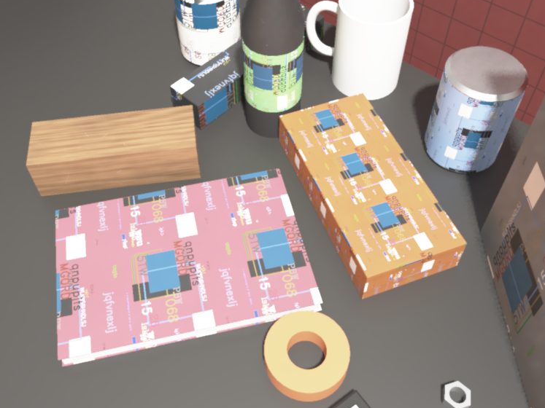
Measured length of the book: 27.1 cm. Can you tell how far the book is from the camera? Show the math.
Real span = 27.1 cm (as stated)
Edges: (57, 289), (300, 236)
Span in pixels = sqrt((300 - 57)**2 + (289 - 236)**2) = 249 px
Focal length ~ 610 px
Distance = focal length * real span / span in pixels = 610 * 27.1 / 249 = 66.4 cm
